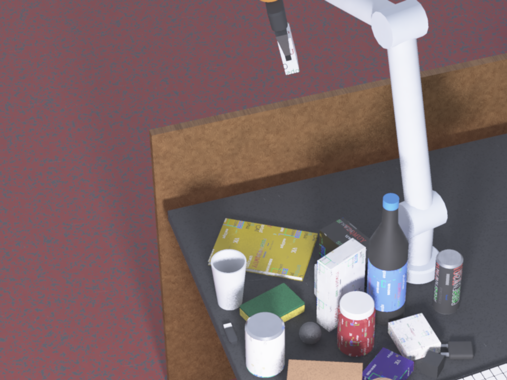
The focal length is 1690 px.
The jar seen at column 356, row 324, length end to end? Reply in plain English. I make the jar seen at column 356, row 324 about 0.13 meters.
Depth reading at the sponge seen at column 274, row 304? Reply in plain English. Around 3.32 meters.
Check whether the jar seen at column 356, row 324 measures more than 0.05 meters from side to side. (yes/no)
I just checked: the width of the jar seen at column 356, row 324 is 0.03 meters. No
